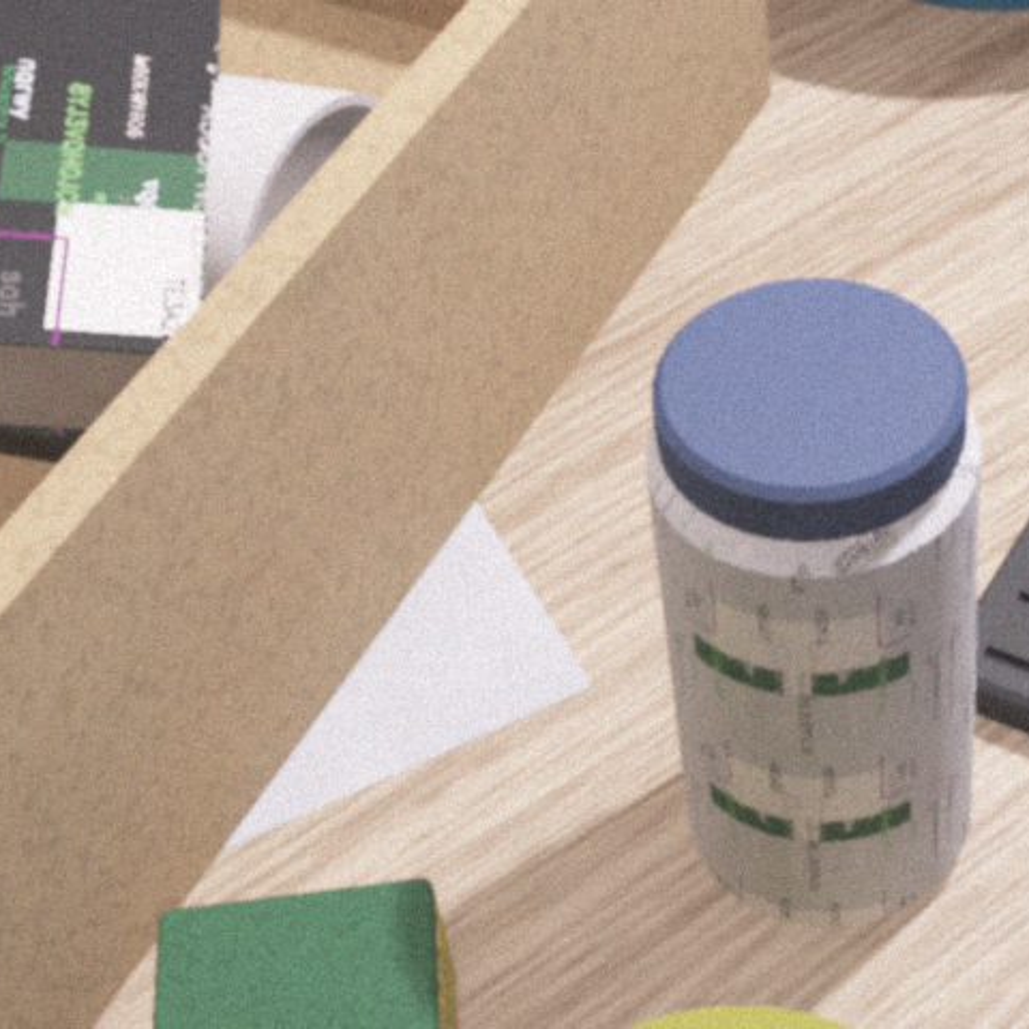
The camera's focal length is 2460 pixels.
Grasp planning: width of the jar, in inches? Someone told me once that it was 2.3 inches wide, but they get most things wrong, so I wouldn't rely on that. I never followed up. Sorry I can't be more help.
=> 2.5
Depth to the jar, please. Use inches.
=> 18.2
